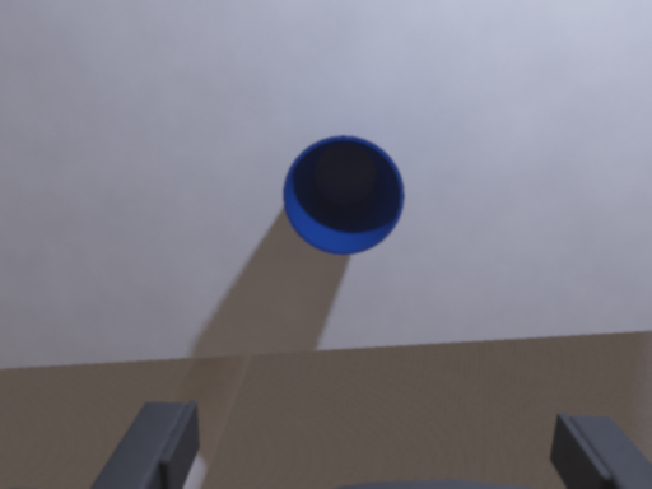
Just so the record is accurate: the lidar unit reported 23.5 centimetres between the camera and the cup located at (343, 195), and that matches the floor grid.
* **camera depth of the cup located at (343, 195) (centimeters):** 23.5
